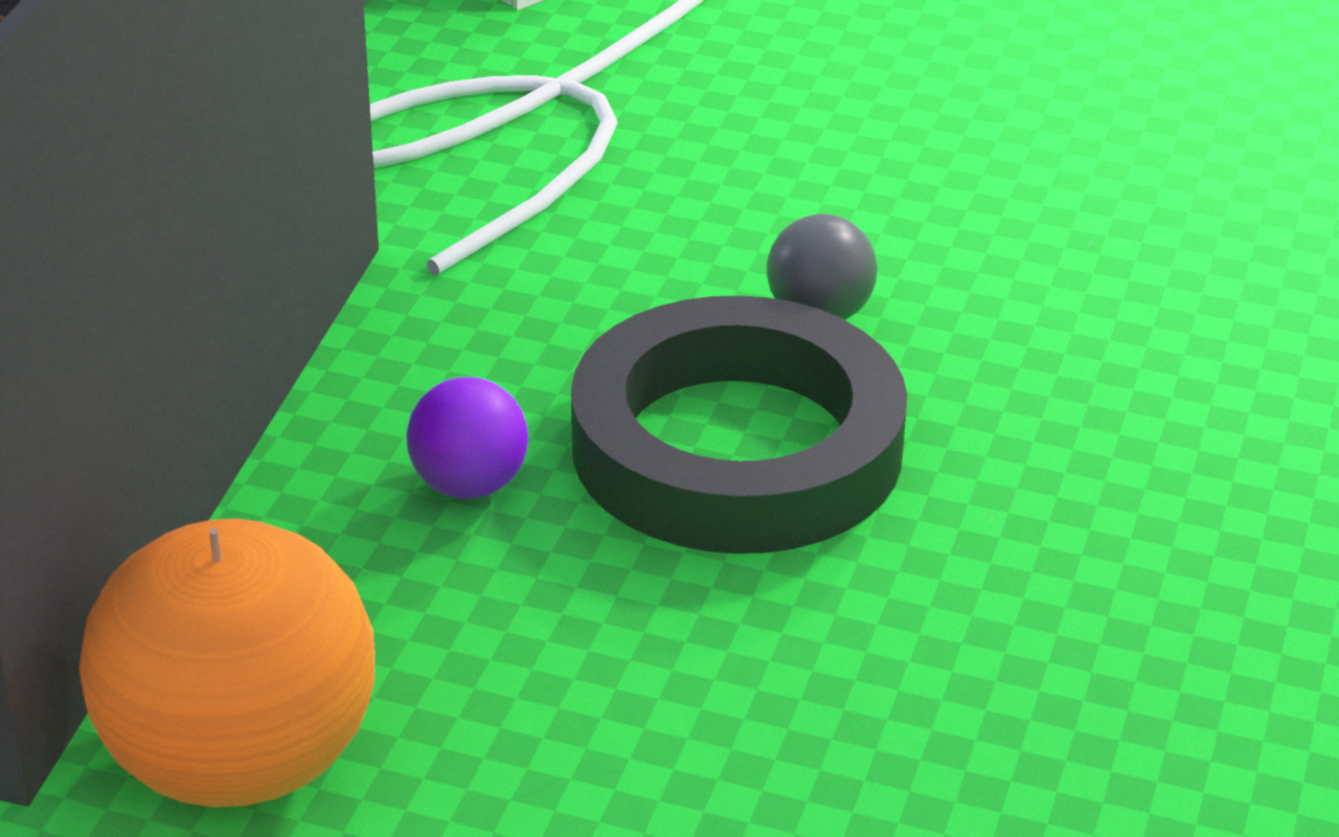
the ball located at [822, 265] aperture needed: 4 centimeters
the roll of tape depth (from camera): 84 centimeters
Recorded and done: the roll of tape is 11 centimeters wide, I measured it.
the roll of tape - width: 11 centimeters
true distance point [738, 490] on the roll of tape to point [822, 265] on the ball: 12 centimeters
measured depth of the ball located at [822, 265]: 94 centimeters
